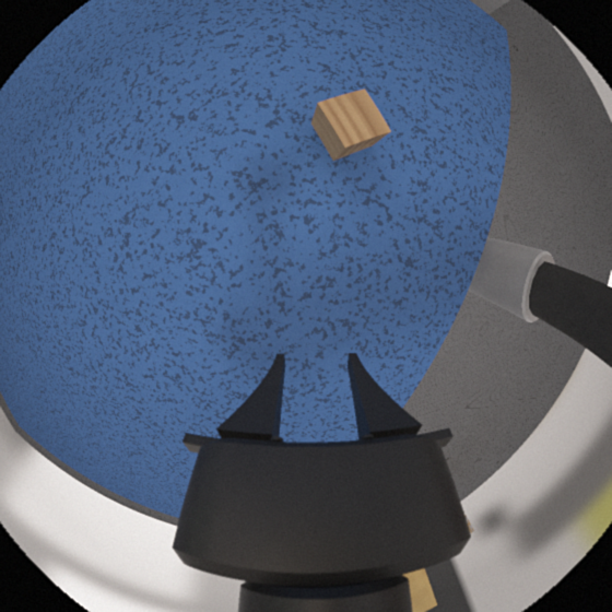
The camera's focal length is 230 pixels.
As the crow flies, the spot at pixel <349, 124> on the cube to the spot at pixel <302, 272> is 4in.
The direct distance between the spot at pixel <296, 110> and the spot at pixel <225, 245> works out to 4in.
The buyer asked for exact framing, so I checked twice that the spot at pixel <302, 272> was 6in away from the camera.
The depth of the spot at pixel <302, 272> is 6in.
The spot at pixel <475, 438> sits 58in from the camera.
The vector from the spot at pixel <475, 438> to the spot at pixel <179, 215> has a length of 97in.
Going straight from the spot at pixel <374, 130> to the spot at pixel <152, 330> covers 8in.
